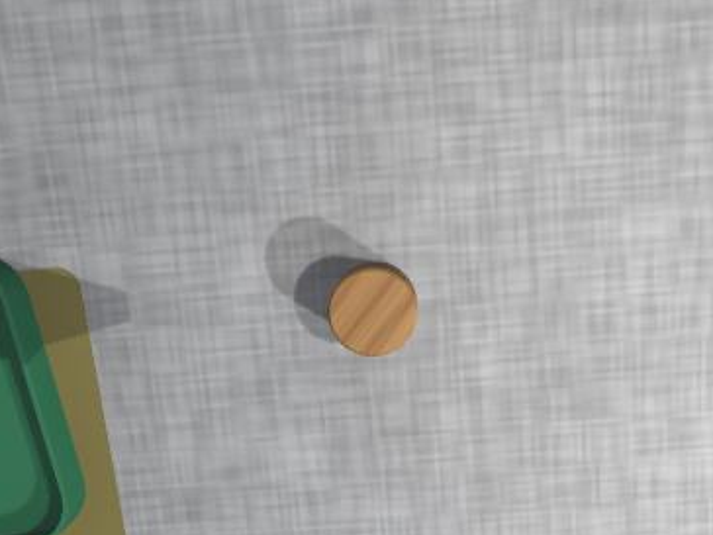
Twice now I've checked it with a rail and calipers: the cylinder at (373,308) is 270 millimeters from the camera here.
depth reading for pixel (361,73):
289 millimeters
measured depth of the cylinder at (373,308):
270 millimeters
